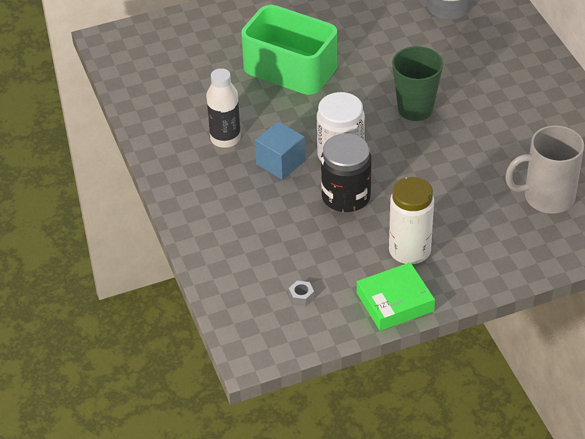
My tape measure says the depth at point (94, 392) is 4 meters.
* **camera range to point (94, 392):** 4 meters
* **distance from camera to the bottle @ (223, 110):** 2.9 meters
